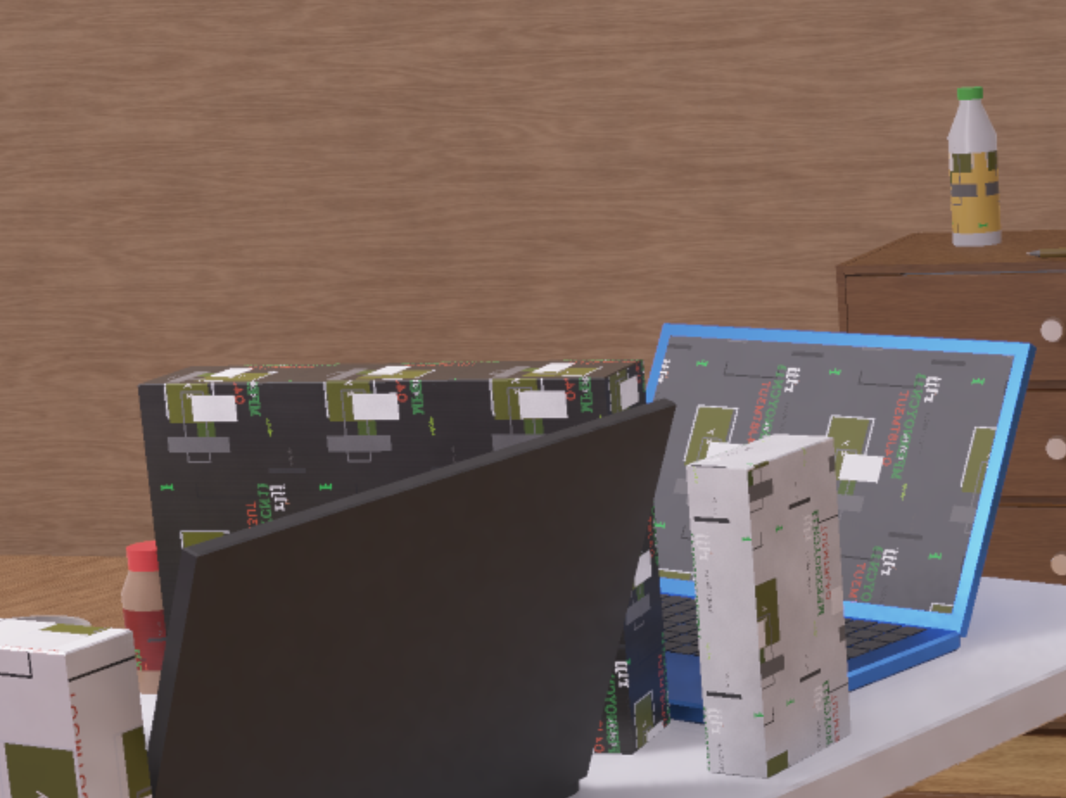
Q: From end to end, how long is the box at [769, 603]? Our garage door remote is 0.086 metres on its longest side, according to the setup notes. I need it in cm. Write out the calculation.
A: Distance from the camera ~ 153.0 cm
Edge pixels: (759, 440), (779, 771)
Span in pixels = sqrt((779 - 759)**2 + (771 - 440)**2) = 332 px
Focal length ~ 2910 px
Physical span = distance from the camera * span in pixels / focal length = 153.0 * 332 / 2910 = 17.5 cm
